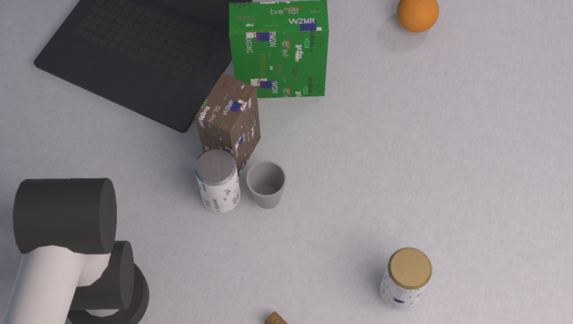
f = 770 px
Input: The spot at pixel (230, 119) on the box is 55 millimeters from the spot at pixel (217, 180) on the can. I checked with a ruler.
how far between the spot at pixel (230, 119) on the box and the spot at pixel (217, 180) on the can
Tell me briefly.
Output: I get 55 millimeters.
